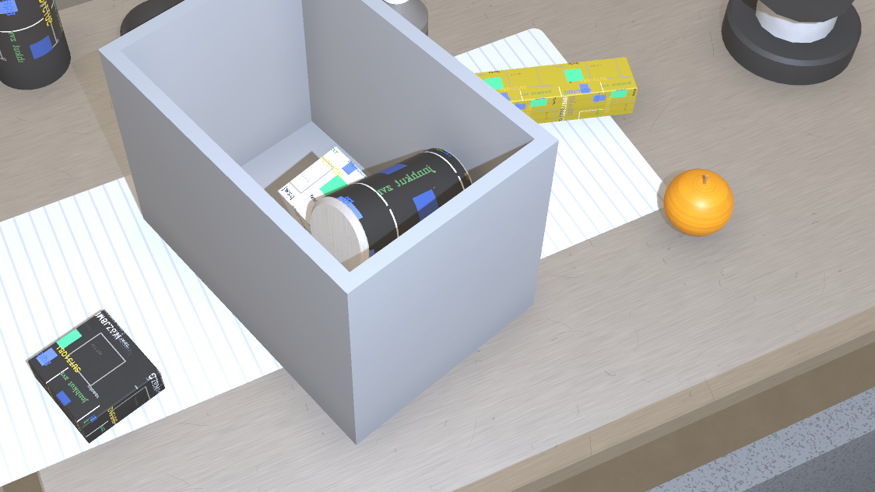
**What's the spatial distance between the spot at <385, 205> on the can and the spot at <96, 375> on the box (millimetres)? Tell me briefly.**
roughly 281 millimeters

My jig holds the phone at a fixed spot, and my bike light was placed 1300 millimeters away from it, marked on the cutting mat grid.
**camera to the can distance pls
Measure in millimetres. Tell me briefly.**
Depth: 933 millimeters.

